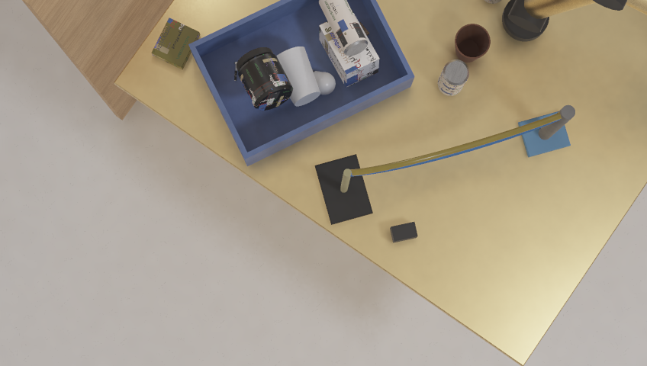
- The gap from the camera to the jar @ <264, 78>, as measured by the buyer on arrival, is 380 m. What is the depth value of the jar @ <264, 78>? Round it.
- It looks closer to 3 m, so I'd double-check that 380 m.
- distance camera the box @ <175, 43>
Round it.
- Maybe 3.2 m.
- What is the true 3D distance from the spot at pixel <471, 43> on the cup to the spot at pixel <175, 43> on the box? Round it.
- About 0.6 m.
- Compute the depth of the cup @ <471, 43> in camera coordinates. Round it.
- 3.2 m or so.
